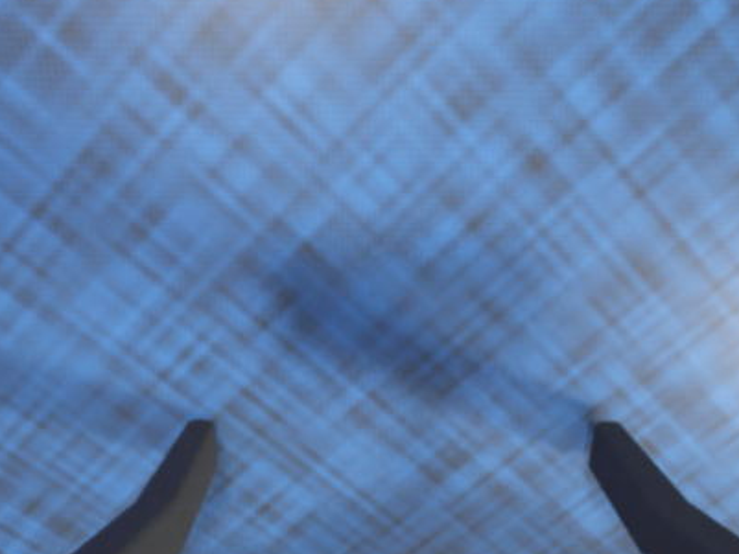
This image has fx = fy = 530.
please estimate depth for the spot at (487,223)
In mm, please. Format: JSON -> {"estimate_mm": 118}
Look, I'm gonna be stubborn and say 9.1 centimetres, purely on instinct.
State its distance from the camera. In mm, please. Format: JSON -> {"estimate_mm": 118}
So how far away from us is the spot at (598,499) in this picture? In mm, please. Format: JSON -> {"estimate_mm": 145}
